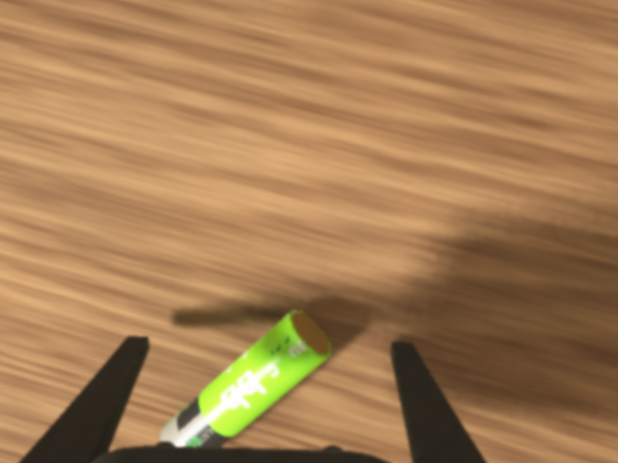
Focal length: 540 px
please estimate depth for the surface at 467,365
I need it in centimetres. 17.7 centimetres.
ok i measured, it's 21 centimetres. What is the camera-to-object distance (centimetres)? 21 centimetres.
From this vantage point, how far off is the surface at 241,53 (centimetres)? 18.7 centimetres.
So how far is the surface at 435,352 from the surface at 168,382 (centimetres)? 11.2 centimetres.
